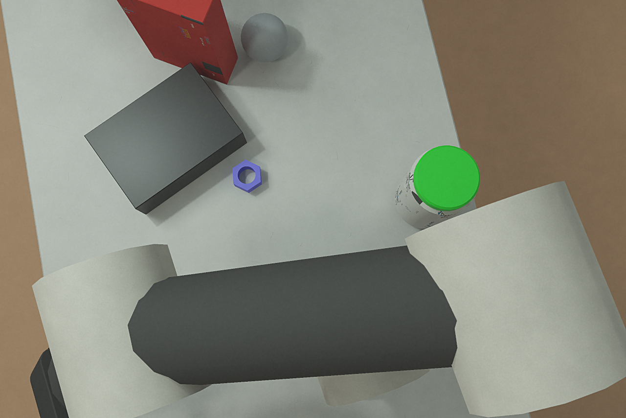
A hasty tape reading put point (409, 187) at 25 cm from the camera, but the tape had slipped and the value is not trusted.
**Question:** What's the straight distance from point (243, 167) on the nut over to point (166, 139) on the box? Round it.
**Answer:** 9 cm

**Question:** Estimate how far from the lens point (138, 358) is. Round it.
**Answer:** 42 cm

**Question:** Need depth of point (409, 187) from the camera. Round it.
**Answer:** 64 cm

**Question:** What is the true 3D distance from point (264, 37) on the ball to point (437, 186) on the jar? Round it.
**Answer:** 27 cm

